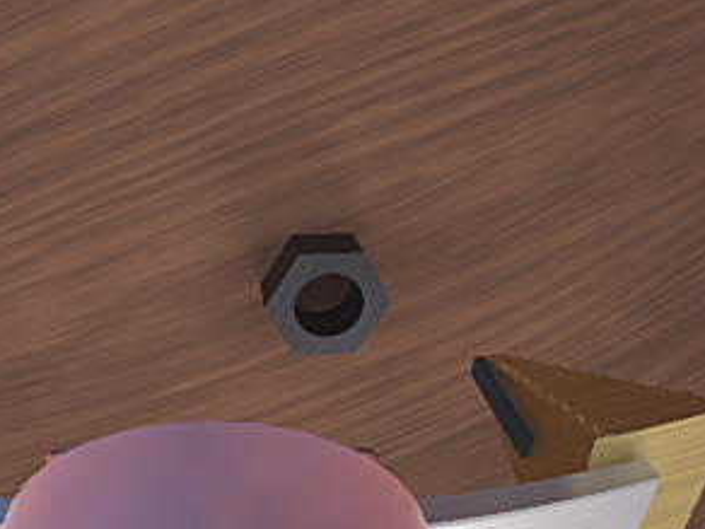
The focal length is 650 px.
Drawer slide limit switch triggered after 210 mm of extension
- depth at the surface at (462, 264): 169 mm
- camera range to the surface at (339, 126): 148 mm
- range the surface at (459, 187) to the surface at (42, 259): 104 mm
